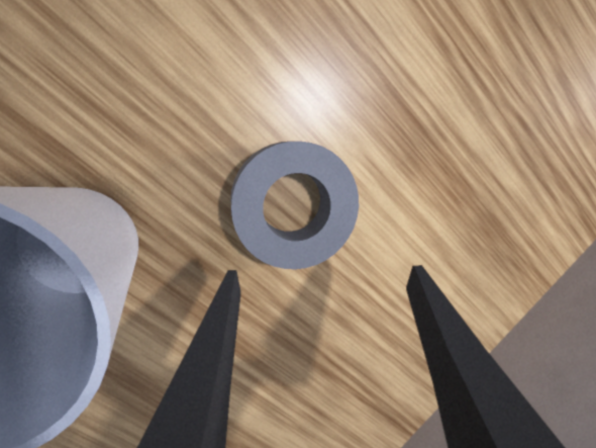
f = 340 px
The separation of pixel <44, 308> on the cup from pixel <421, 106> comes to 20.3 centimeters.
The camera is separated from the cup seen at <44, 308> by 14.9 centimeters.
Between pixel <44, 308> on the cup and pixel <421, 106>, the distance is 20.3 centimeters.
